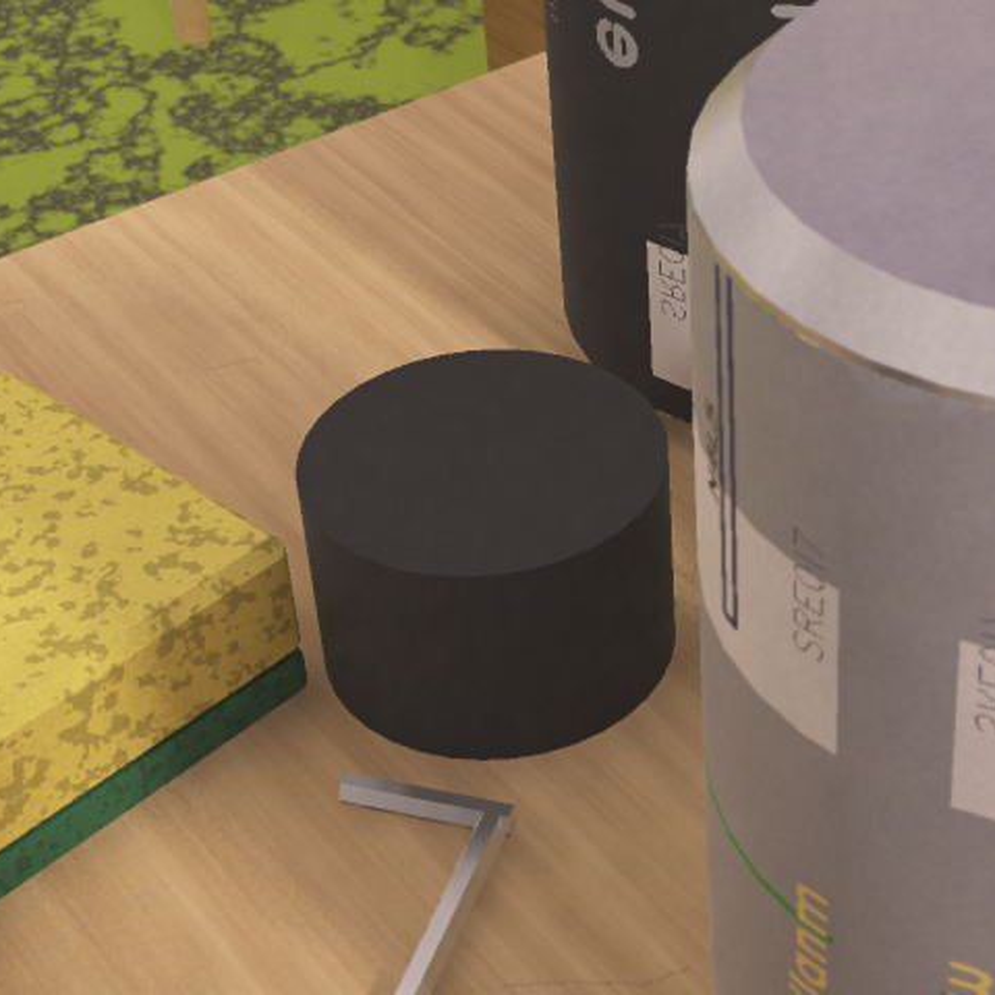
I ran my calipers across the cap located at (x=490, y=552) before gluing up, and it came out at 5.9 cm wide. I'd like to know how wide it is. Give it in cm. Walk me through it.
Physical span ≈ 5.9 cm (your figure)
There's nothing to calculate: the width is 5.9 cm.
